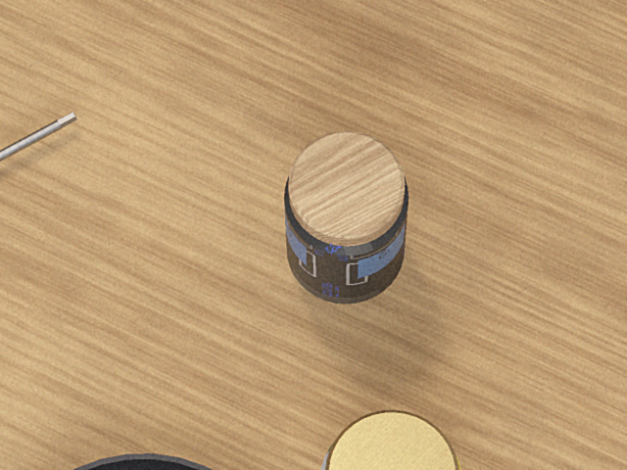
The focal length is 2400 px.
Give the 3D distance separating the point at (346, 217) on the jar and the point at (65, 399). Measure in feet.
0.6 feet
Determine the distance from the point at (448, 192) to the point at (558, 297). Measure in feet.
It comes to 0.3 feet.
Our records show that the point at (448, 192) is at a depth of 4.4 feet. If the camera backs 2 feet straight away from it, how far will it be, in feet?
That comes to 6.4 feet.
